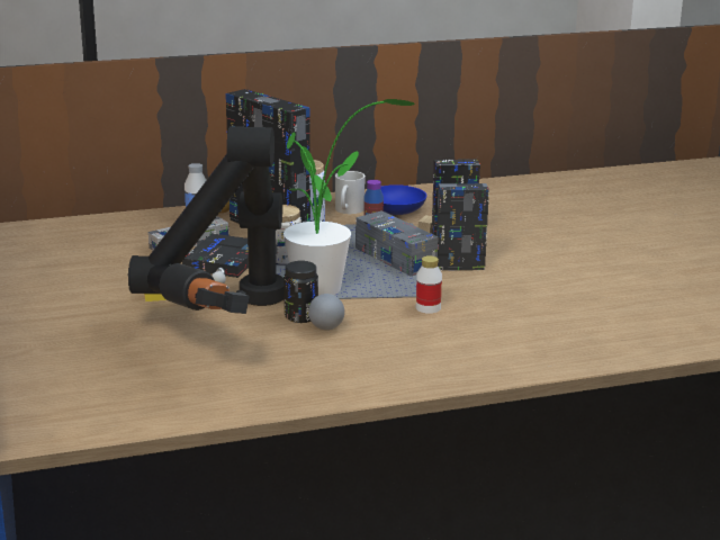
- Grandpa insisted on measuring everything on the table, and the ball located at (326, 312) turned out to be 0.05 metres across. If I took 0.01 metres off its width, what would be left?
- 0.04 metres.
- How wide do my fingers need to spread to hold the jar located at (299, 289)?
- About 0.05 metres.
